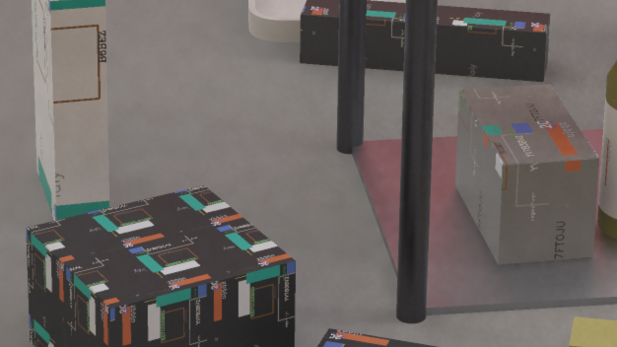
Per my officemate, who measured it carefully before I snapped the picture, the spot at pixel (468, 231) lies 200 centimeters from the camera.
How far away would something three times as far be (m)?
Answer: 6 m.
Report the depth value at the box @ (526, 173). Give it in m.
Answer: 1.92 m.
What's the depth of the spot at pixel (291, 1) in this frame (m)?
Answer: 2.4 m.
